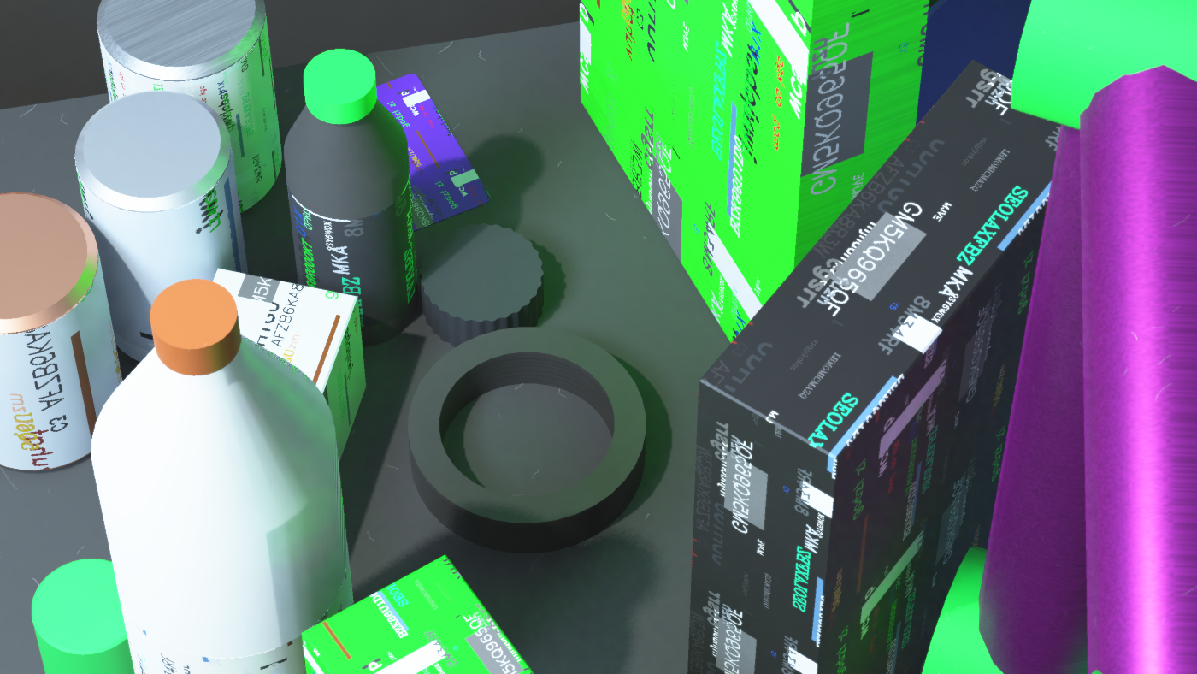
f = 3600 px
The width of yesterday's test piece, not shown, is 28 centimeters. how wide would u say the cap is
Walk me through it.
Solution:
Depth ≈ 160.4 cm
Opposite edges: (422, 295), (541, 265)
Apparent span = sqrt((541 - 422)^2 + (295 - 265)^2) = 123 px
Physical span = depth * apparent span / focal length = 160.4 * 123 / 3600 = 5.5 cm
